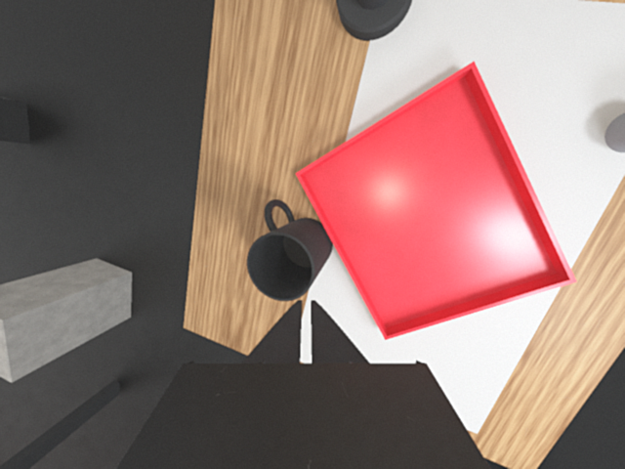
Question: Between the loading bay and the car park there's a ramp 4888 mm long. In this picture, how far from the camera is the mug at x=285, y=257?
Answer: 379 mm

